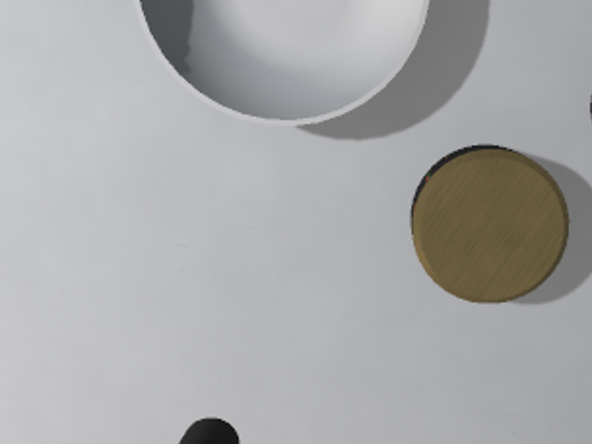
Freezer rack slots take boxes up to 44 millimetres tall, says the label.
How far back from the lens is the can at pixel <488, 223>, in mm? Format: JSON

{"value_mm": 322}

